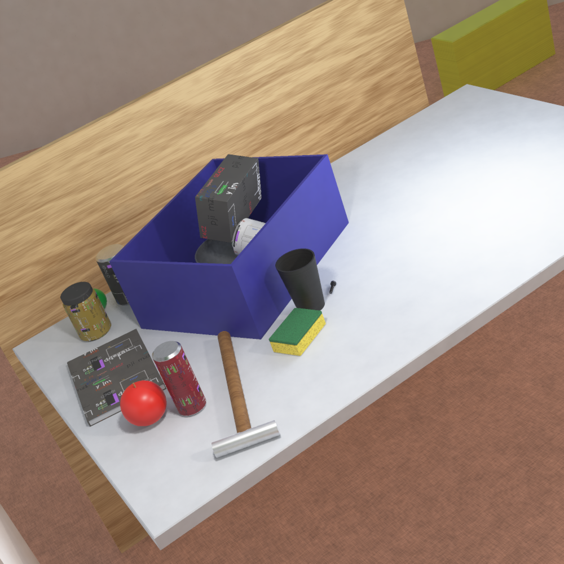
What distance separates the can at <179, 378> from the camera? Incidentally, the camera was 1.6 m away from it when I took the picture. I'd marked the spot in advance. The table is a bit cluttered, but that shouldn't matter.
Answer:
1.6 m
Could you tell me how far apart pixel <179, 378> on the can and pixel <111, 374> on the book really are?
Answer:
0.26 m
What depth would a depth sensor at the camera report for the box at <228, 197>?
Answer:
1.83 m
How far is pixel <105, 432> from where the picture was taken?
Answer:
1.68 m
